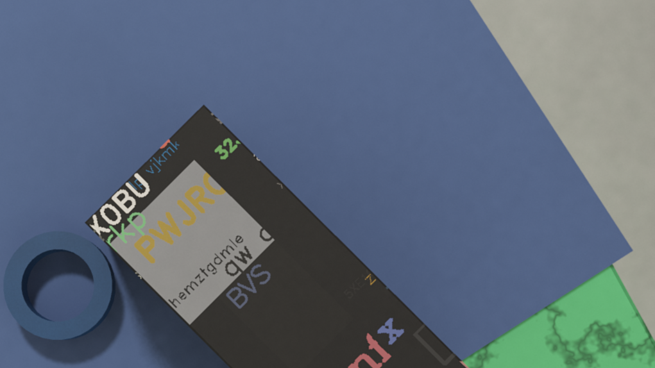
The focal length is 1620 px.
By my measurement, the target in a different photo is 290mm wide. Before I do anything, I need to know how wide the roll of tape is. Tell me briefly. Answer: Probably around 49mm.
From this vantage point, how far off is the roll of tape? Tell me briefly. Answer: 712mm from the camera.
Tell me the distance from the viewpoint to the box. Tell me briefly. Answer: The depth is 637mm.
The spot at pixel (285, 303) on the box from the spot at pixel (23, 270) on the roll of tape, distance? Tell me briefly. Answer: It's about 136mm.
